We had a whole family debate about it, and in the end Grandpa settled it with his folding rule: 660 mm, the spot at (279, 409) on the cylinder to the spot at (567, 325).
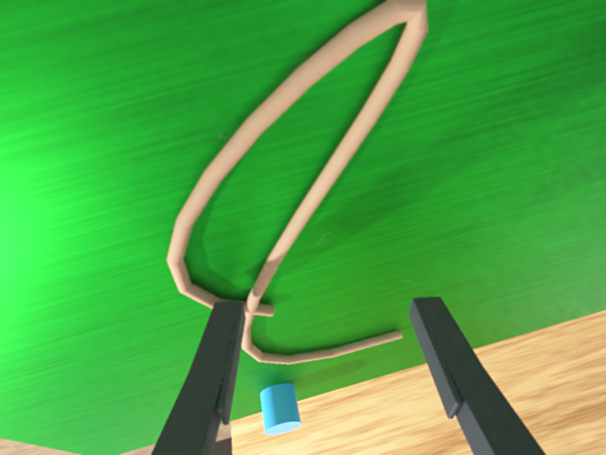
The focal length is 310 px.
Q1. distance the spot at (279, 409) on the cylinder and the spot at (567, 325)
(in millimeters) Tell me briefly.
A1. It comes to 660 mm.

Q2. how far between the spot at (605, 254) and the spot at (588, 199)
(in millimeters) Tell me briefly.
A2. 74 mm

